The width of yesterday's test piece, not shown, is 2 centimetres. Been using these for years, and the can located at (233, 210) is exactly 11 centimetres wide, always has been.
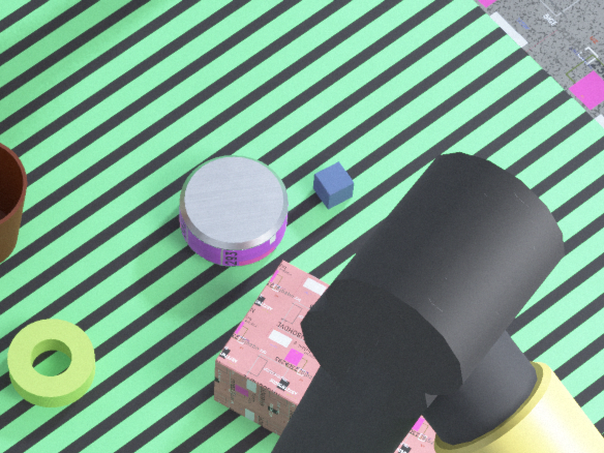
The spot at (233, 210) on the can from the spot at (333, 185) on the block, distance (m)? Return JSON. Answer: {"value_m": 0.11}
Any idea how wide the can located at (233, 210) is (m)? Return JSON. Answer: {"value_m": 0.11}
